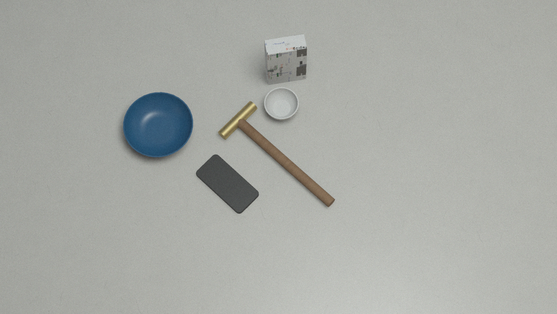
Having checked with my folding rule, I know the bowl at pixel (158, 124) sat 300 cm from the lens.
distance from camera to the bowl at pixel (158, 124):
300 cm
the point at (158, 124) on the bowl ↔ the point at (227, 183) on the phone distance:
26 cm
